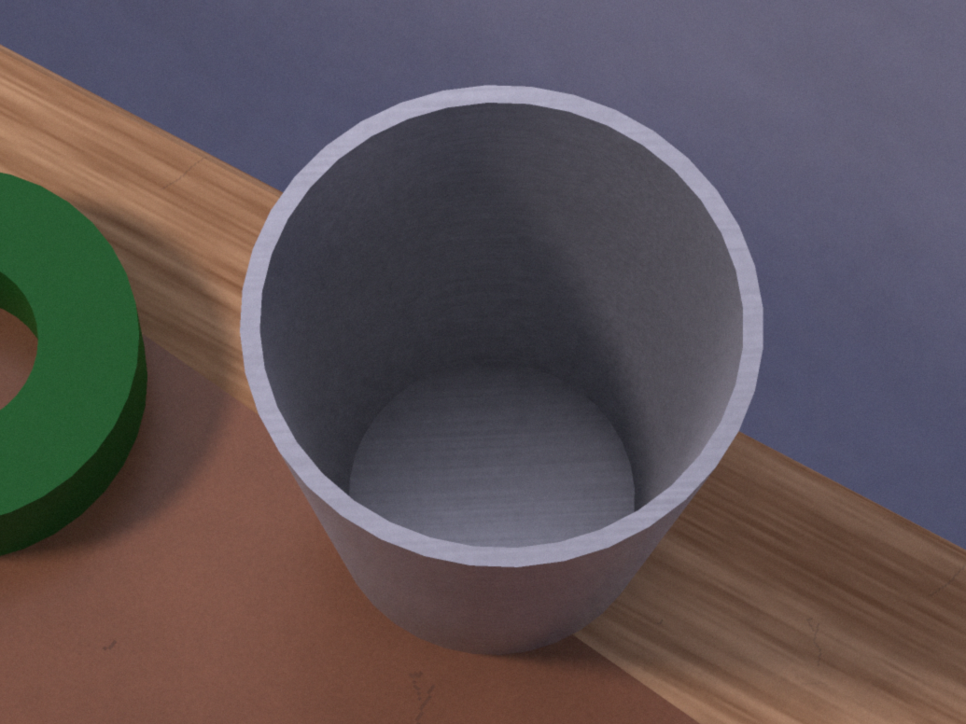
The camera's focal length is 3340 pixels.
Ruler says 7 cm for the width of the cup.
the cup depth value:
52 cm
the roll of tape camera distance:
50 cm
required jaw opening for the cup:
7 cm
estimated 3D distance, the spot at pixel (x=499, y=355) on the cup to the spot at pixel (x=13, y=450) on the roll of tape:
8 cm
